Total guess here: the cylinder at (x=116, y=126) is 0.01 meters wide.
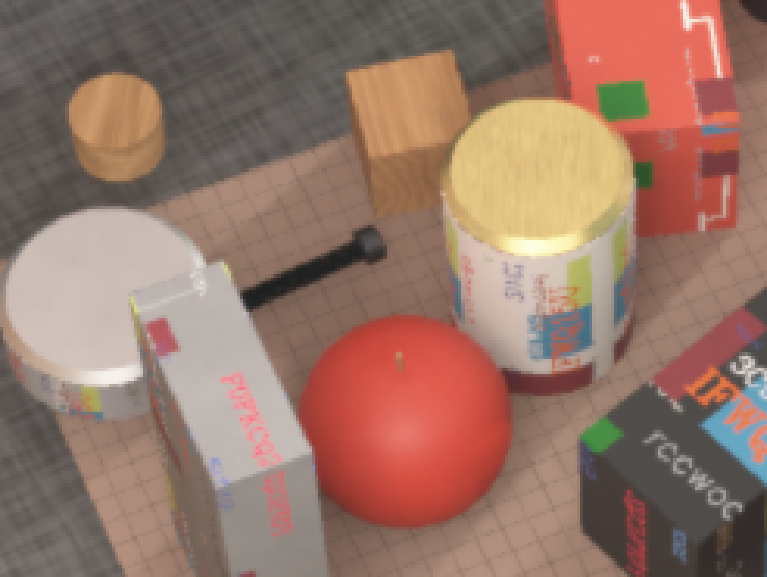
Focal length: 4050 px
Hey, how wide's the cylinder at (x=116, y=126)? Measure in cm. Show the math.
Depth ≈ 167.0 cm
Edges: (73, 127), (163, 127)
Span in the image = 163 − 73 = 90 px
Real span = depth × span in the image / focal length = 167.0 × 90 / 4050 = 3.7 cm
